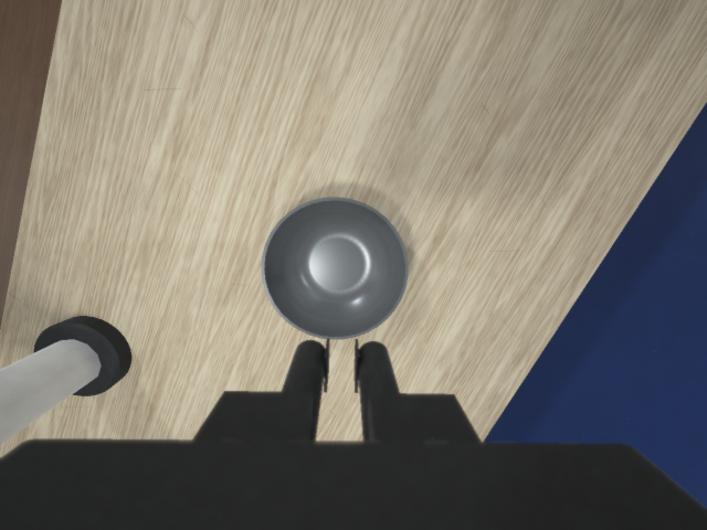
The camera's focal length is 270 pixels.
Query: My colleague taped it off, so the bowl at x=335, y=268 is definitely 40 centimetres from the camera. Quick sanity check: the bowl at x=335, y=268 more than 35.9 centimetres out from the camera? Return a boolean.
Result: true
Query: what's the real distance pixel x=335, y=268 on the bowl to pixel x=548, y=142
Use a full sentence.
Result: The distance from pixel x=335, y=268 on the bowl to pixel x=548, y=142 is 34.3 centimetres.
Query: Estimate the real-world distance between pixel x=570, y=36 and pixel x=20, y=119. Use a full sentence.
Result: Taking depth into account, pixel x=570, y=36 and pixel x=20, y=119 are 218.5 centimetres apart.
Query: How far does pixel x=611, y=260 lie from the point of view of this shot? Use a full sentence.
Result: The camera is separated from pixel x=611, y=260 by 74.2 centimetres.
